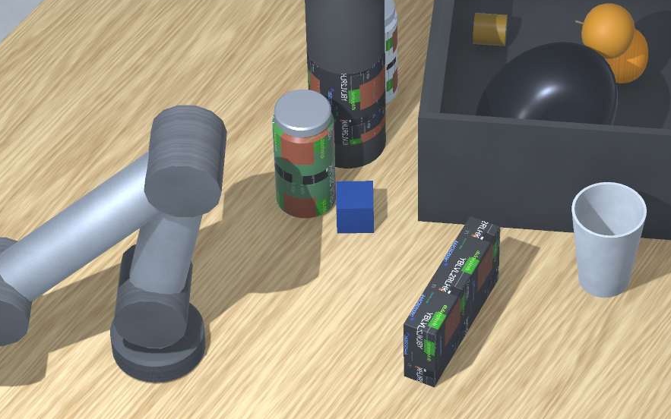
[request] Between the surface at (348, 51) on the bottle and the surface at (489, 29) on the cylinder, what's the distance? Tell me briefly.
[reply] roughly 0.3 metres
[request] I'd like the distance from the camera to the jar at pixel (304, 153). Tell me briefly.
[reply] Close to 3.14 metres.
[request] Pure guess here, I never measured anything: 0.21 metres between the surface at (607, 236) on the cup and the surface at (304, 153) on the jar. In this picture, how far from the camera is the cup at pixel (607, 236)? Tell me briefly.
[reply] Estimated at 3.05 metres.
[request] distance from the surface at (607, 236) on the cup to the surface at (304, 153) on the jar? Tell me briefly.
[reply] Roughly 0.35 metres.
